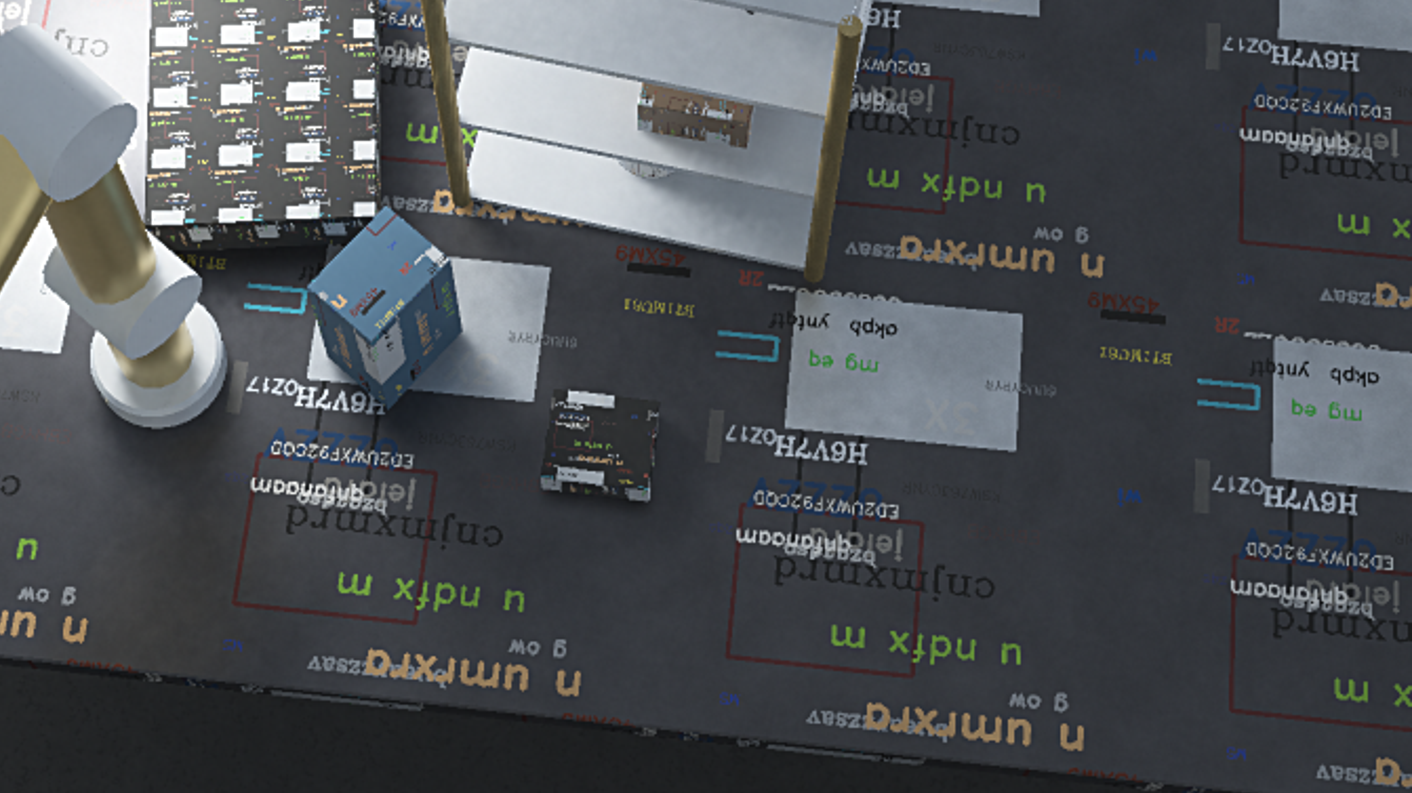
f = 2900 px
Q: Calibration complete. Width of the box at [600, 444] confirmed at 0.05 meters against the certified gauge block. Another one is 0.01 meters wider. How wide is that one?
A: 0.06 meters.
